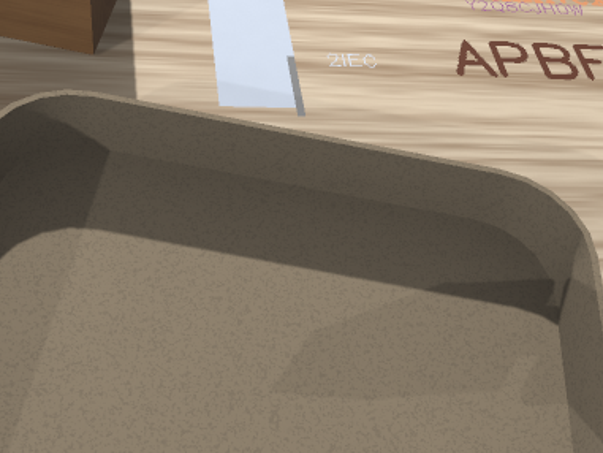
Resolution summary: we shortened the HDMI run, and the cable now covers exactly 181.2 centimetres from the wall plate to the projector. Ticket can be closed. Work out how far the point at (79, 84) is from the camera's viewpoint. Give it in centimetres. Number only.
27.2
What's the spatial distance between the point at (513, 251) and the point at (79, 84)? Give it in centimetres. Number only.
16.6
